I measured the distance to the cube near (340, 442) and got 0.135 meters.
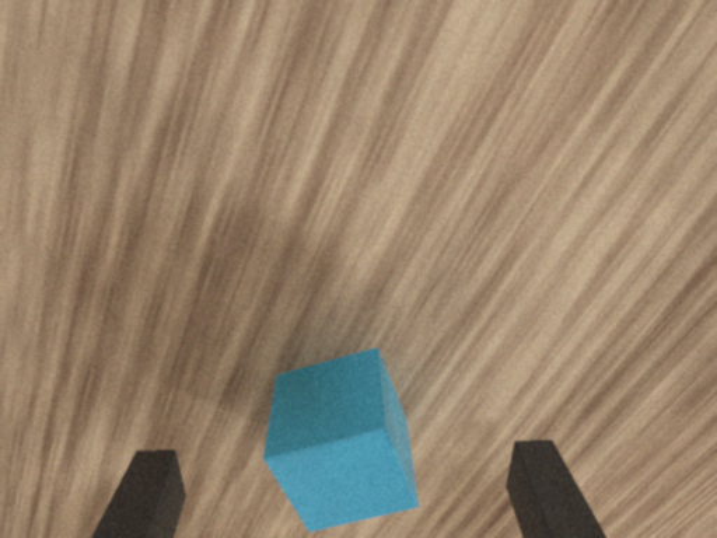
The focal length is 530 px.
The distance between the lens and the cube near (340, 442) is 0.135 meters.
